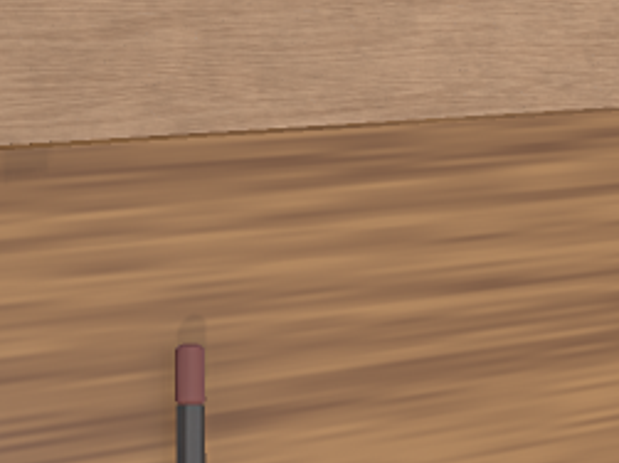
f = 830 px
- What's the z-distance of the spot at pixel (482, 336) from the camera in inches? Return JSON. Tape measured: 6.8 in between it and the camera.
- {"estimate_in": 6.8}
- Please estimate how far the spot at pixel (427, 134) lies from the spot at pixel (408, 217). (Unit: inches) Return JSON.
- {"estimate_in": 0.7}
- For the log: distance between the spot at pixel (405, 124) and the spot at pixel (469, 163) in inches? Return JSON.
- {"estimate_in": 0.6}
